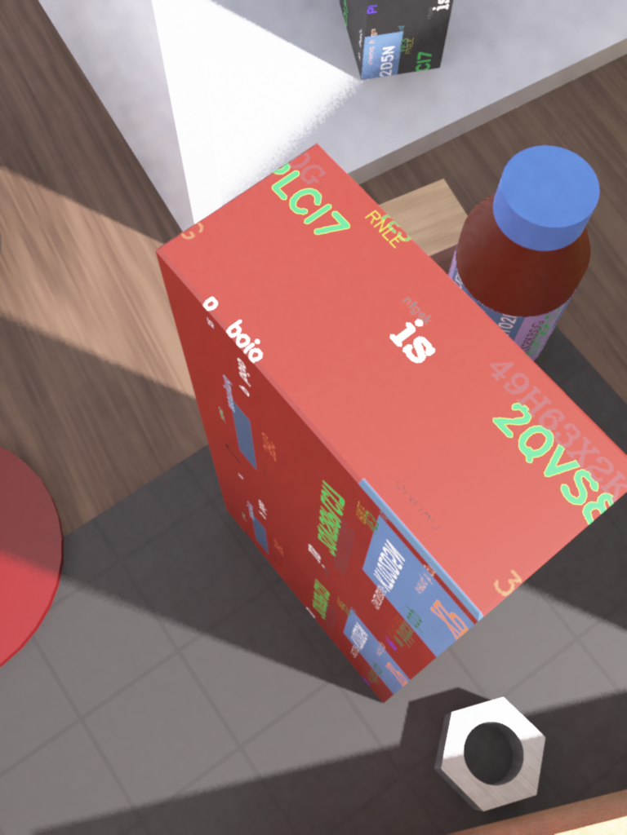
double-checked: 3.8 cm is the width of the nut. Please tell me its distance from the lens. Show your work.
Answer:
Actual size = 3.8 cm (your figure)
Opposite edges: (437, 771), (544, 738)
Size in pixels = √((544 - 437)² + (771 - 738)²) = 112 px
Focal length ≈ 910 px
Depth = focal length · actual size / size in pixels = 910 · 3.8 / 112 = 30.9 cm
